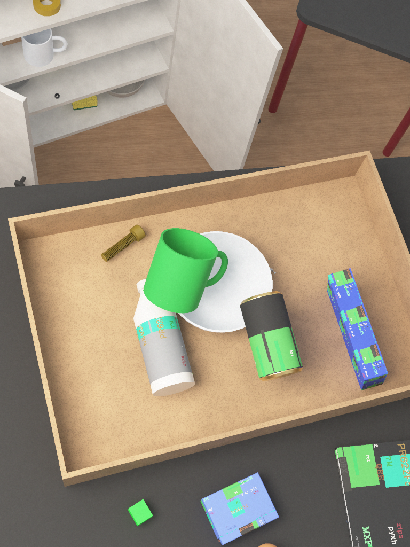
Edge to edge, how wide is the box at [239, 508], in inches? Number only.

3.6

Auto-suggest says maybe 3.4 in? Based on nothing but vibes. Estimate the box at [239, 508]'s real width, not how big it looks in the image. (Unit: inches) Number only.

3.6

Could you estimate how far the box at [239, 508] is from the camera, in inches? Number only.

46.2

